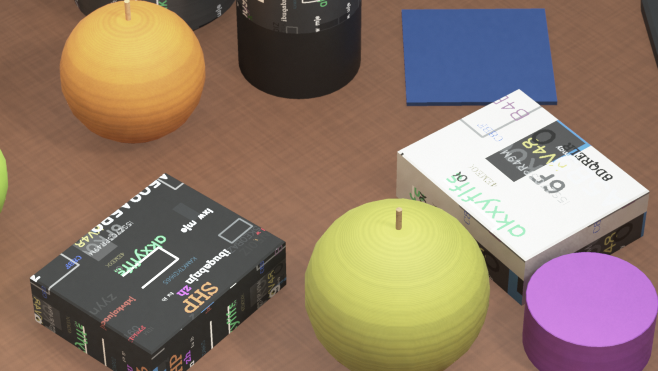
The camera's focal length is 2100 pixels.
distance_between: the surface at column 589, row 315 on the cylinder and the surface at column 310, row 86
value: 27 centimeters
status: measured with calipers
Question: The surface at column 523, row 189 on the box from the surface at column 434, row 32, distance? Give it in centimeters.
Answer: A straight line from the surface at column 523, row 189 on the box to the surface at column 434, row 32 would be 19.5 centimeters long.

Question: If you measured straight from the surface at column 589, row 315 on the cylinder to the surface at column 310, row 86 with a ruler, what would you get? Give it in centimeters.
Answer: Going straight from the surface at column 589, row 315 on the cylinder to the surface at column 310, row 86 covers 27 centimeters.

